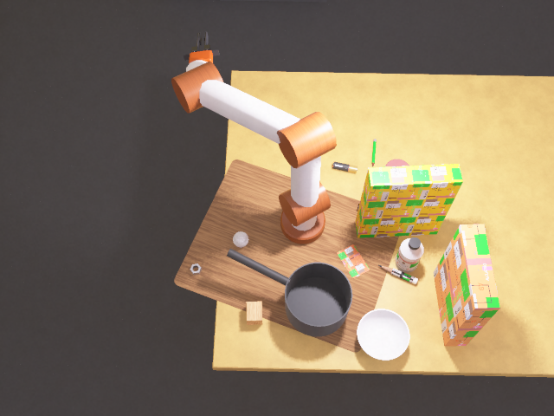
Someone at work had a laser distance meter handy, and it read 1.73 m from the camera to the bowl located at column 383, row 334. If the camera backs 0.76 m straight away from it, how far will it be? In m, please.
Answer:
2.49 m
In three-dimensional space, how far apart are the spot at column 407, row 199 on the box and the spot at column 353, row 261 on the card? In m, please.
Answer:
0.25 m
